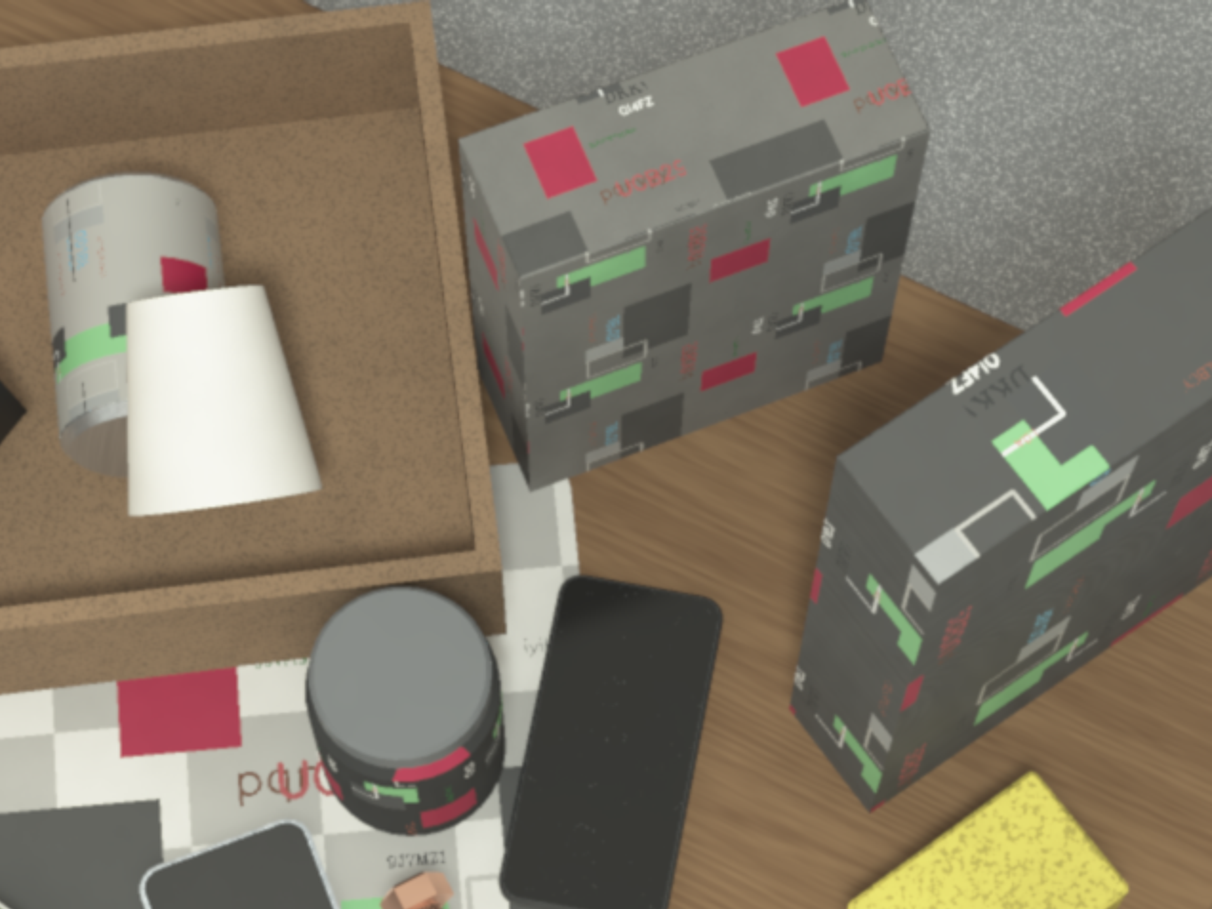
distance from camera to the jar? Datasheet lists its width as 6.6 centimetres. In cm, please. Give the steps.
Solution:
True size: about 6.6 cm (as stated)
Endpoints: (313, 734), (499, 688)
Size in the image = sqrt((499 - 313)^2 + (734 - 688)^2) = 192 px
Focal length: about 3110 px
Distance = focal length * true size / size in the image = 3110 * 6.6 / 192 = 106.9 cm
